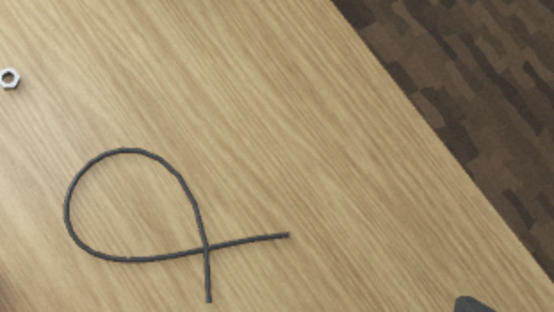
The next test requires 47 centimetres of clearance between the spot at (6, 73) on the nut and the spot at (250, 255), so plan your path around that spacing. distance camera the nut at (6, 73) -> 43.5 centimetres
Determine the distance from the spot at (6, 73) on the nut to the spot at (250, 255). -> 20.4 centimetres
